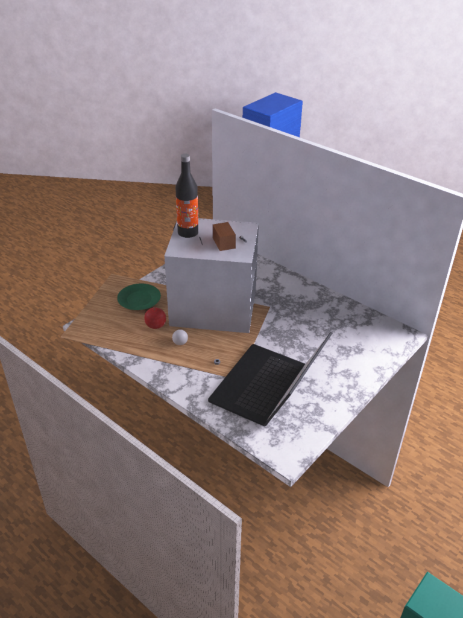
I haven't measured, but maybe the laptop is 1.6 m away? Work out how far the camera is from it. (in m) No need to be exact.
2.1
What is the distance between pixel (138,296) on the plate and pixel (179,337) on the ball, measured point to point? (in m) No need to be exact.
0.3
